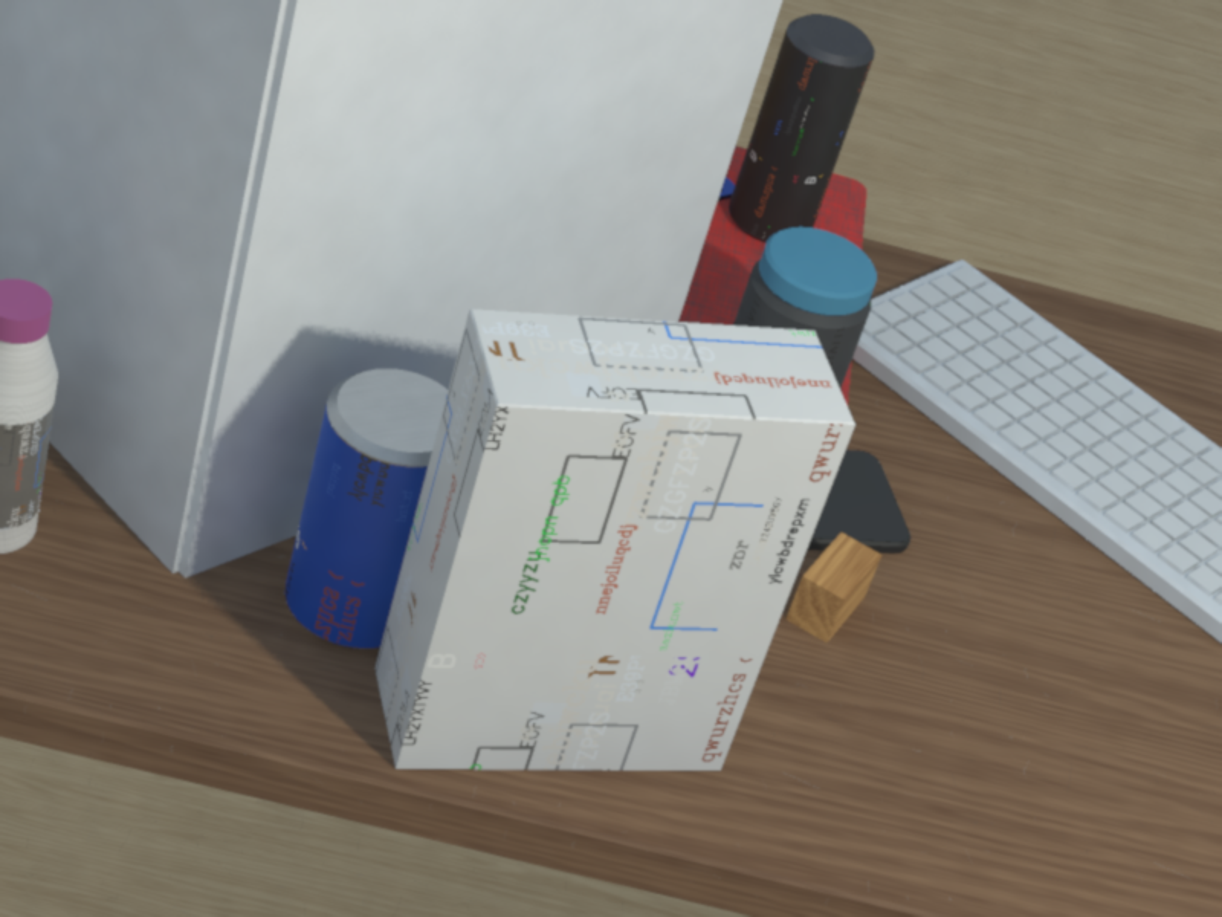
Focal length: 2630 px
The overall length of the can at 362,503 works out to 5 in.
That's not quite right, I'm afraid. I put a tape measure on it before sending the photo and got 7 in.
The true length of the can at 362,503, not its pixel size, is 7 in.
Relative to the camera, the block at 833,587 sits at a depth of 69 in.
